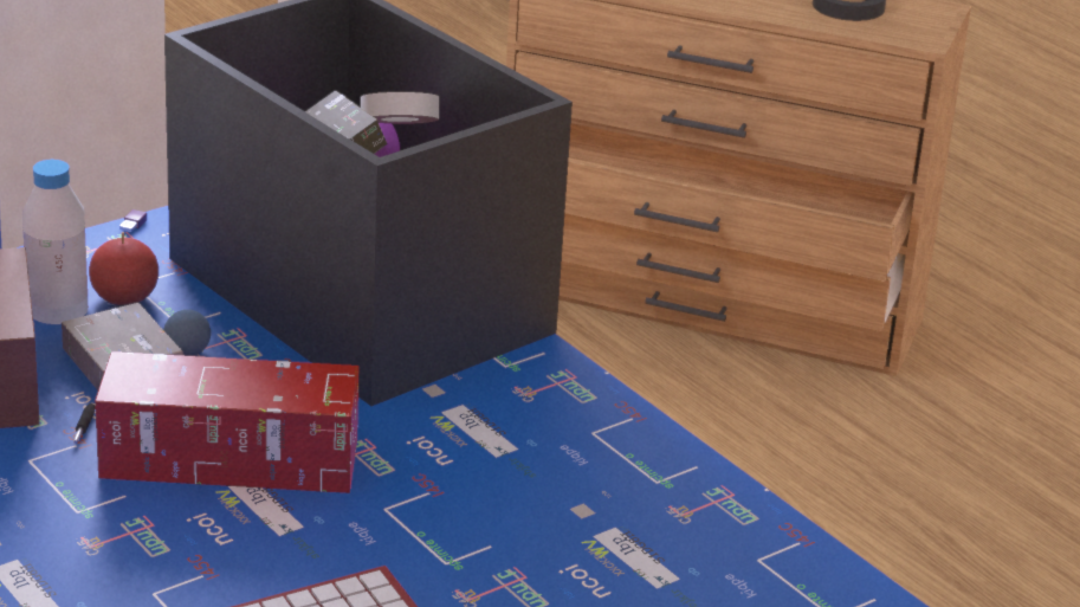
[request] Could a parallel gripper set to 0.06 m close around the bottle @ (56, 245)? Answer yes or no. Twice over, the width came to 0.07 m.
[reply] no
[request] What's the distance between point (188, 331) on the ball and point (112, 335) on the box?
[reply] The direct distance between point (188, 331) on the ball and point (112, 335) on the box works out to 0.09 m.
